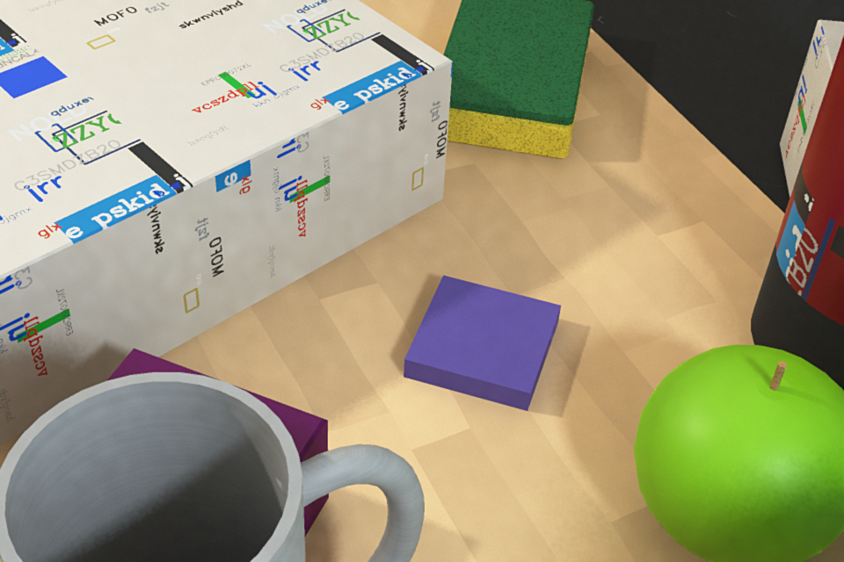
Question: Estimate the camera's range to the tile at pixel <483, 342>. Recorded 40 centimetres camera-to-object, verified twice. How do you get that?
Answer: Depth = 40.0 cm (your figure)
Answer: 40.0 cm
